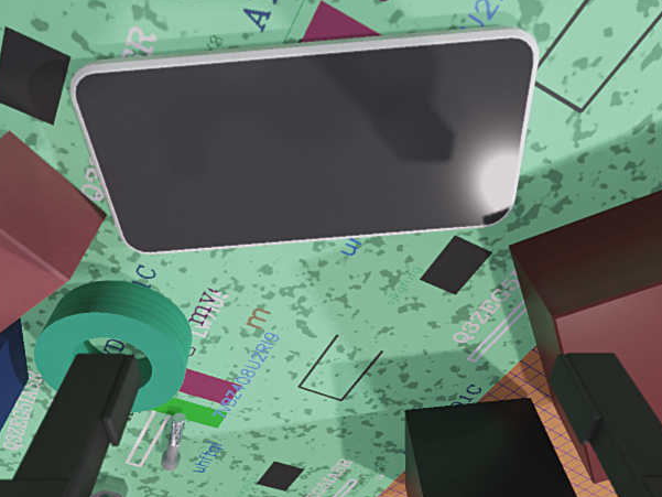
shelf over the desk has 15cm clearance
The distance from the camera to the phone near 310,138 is 16.4cm.
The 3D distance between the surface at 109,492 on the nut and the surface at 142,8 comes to 24.1cm.
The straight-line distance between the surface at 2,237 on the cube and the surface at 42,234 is 1.2cm.
